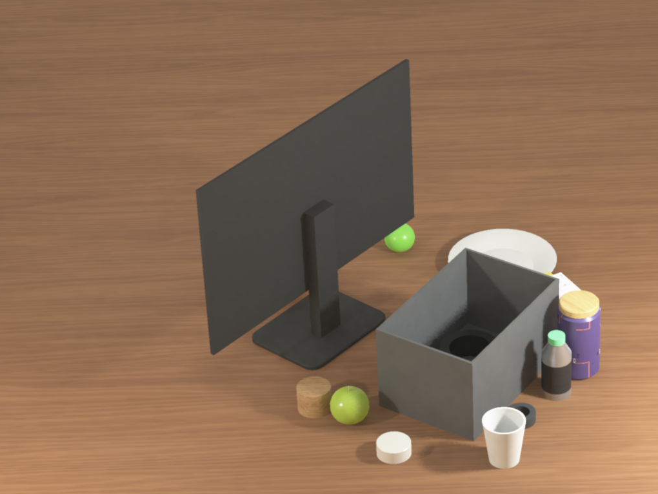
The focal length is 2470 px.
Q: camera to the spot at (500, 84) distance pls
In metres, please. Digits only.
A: 5.38
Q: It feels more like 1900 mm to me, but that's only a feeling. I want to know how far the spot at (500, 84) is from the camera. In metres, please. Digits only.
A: 5.38
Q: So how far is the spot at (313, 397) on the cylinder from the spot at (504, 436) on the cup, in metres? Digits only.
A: 0.37
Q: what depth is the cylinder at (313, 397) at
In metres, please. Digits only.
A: 4.41
